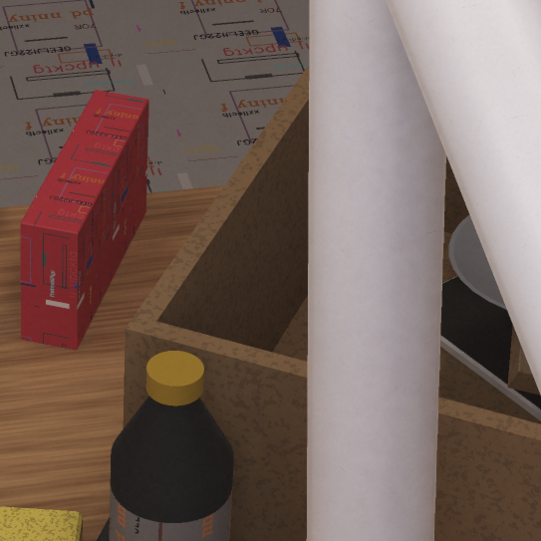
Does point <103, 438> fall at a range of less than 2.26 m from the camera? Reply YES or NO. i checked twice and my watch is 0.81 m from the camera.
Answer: YES
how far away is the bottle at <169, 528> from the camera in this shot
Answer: 1.51 m
